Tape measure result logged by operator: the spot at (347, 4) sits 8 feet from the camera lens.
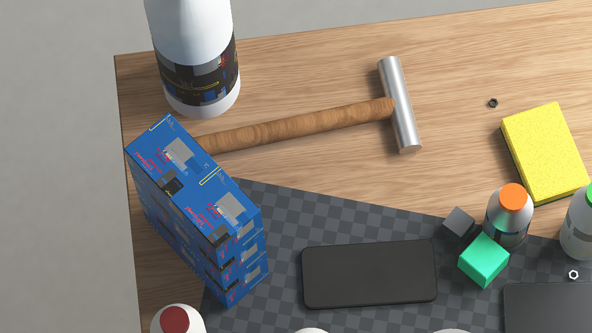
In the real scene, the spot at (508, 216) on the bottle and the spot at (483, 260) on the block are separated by 0.2 feet, point to point.
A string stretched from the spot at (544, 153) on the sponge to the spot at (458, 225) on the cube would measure 0.3 feet.
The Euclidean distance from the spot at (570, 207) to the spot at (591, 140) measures 0.4 feet.
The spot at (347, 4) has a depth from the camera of 8 feet.
